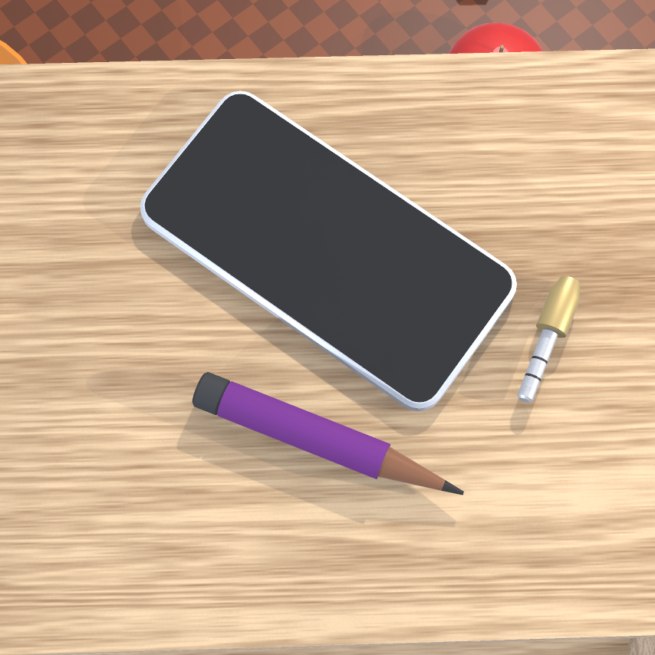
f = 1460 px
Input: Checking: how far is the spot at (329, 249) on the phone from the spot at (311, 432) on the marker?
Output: 3 inches
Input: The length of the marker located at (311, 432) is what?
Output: 4.3 inches
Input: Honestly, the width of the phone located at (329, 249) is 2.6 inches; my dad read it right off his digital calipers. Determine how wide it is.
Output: 2.6 inches
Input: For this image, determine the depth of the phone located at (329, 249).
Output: 21.7 inches
